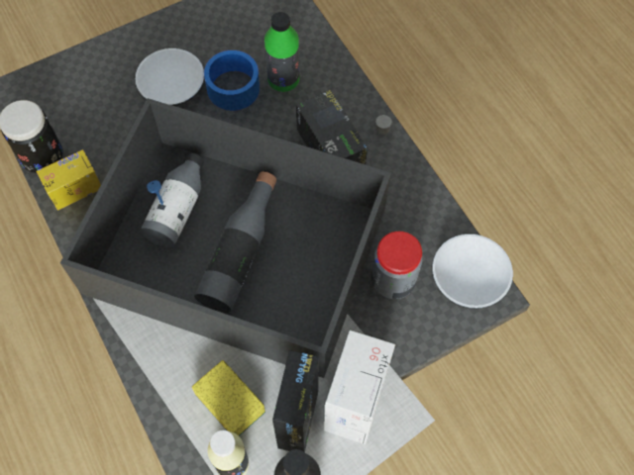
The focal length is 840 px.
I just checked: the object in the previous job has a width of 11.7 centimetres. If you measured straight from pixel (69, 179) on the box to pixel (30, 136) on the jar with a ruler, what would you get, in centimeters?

Roughly 8.9 centimetres.

